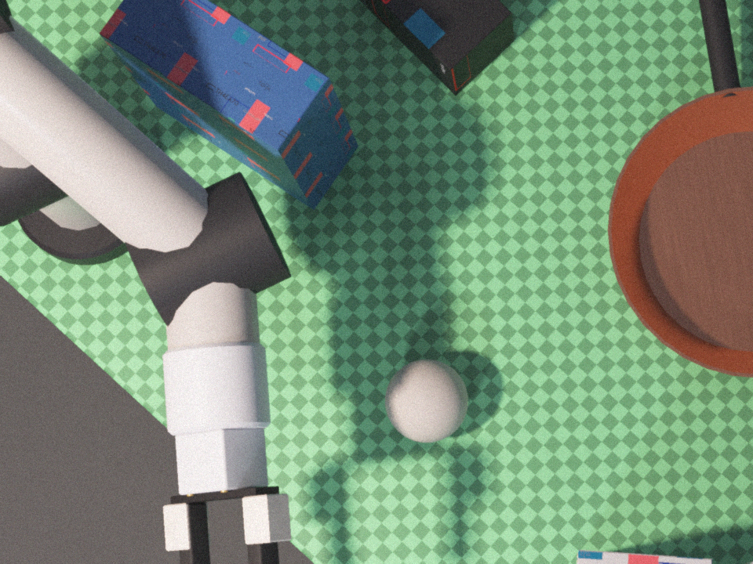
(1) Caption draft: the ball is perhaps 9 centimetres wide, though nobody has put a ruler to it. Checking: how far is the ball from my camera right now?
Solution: roughly 149 centimetres
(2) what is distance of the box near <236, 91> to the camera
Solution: roughly 140 centimetres
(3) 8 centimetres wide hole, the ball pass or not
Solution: yep
